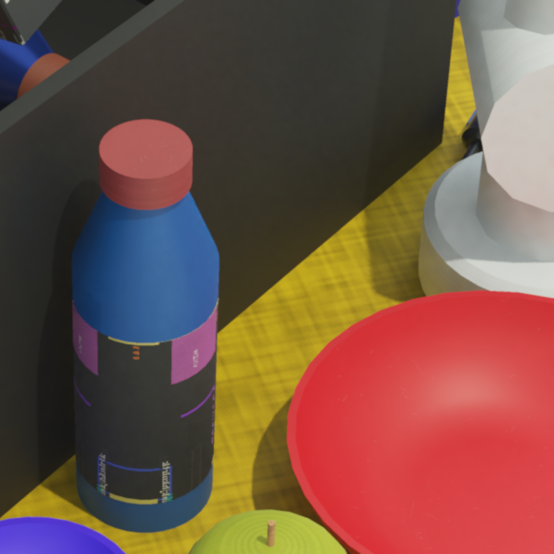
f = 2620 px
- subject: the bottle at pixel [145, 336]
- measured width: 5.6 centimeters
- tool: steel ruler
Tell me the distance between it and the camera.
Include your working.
Actual size ~ 5.6 cm (from the question)
Endpoints: (73, 326), (217, 326)
Size in the image = 217 - 73 = 144 px
Distance from the camera = focal length * actual size / size in the image = 2620 * 5.6 / 144 = 101.9 cm
